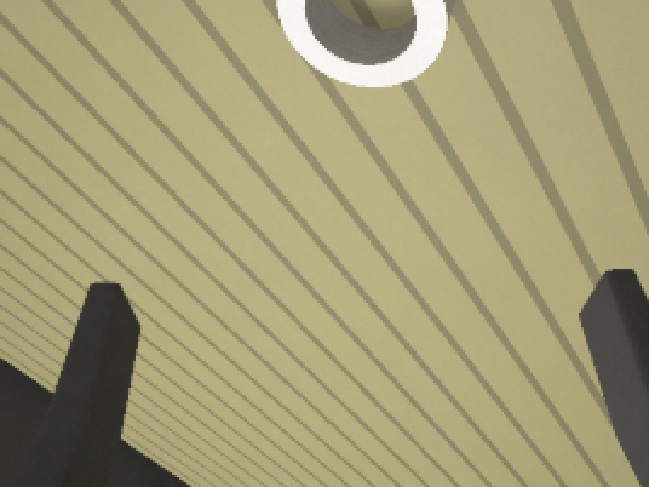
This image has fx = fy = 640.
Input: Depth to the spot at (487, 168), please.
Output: 22.9 cm
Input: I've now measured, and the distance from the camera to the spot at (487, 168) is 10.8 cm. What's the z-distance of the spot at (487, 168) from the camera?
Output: 10.8 cm
